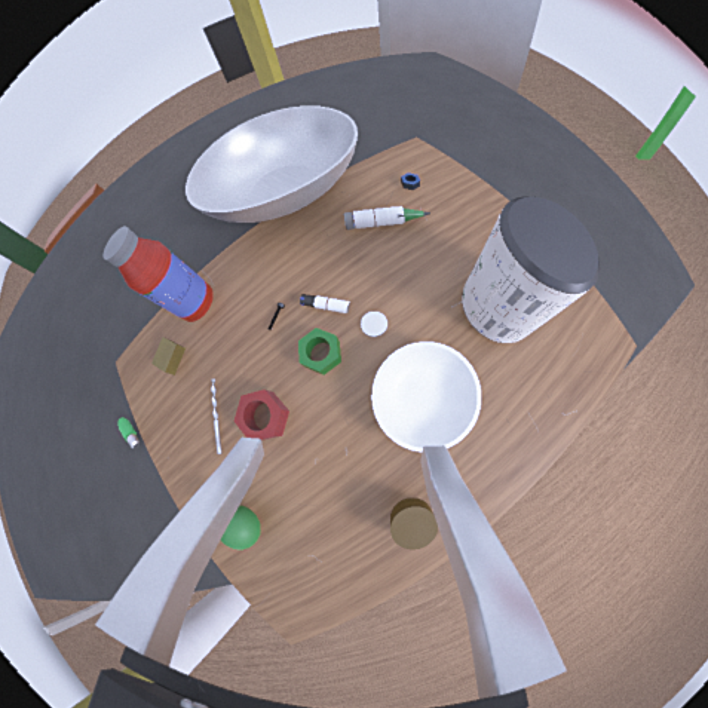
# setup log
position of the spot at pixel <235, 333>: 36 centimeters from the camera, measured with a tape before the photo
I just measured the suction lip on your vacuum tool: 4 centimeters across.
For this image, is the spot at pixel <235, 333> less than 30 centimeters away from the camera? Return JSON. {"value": false}
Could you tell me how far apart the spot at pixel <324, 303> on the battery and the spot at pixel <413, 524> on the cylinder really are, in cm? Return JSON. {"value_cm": 27}
